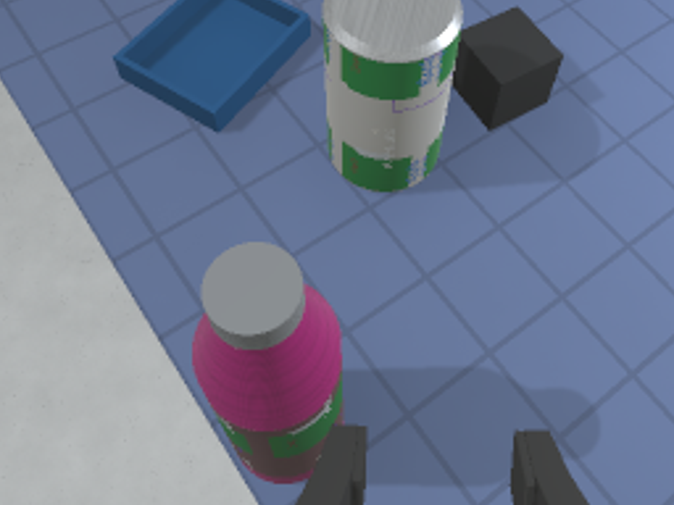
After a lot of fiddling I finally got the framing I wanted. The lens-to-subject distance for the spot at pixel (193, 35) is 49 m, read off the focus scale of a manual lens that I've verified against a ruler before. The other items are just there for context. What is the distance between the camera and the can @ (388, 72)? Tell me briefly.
The camera is 33.5 centimetres from the can @ (388, 72).

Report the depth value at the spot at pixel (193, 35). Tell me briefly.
49 m can't be right. It looks like about 48.6 centimetres.

